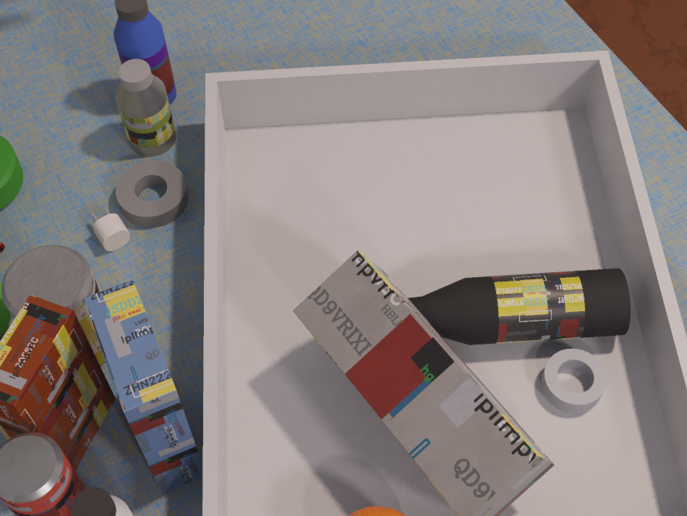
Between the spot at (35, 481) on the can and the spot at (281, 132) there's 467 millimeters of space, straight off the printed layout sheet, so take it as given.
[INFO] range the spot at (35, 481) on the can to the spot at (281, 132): 467 millimeters
